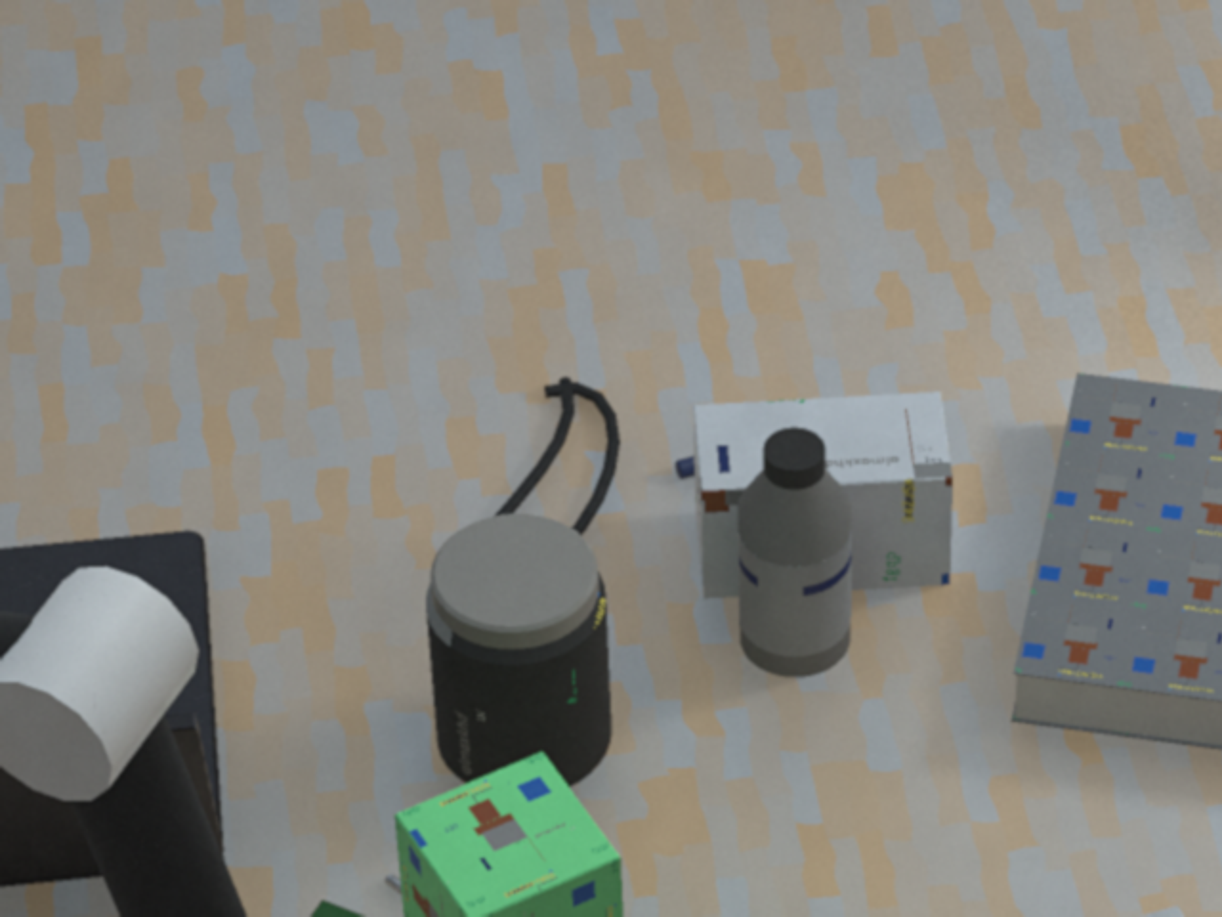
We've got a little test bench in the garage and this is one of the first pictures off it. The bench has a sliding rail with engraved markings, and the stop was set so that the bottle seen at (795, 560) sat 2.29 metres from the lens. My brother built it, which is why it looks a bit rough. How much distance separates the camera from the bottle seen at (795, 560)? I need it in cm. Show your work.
Depth: about 229.0 cm (from the question)
So the depth is 229.0 cm.
